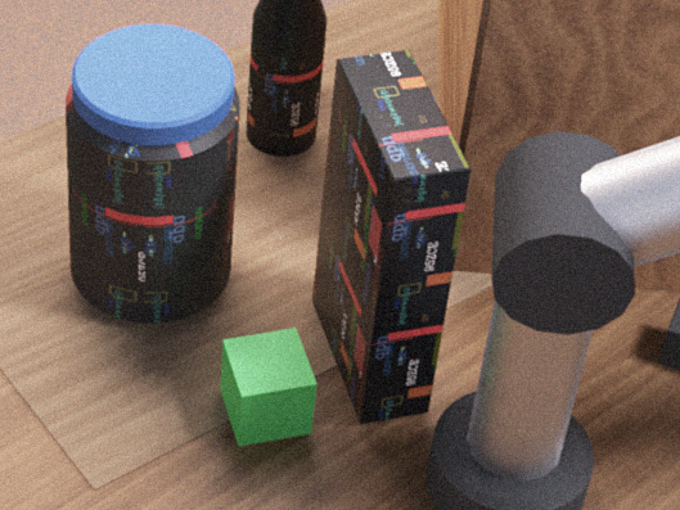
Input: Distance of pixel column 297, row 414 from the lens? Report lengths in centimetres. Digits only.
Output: 89.3
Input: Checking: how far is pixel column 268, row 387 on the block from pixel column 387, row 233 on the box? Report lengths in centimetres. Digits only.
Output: 11.1
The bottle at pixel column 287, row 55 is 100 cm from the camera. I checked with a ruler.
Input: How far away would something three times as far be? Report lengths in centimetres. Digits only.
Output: 300
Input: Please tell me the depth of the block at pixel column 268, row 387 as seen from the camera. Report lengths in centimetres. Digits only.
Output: 87.6
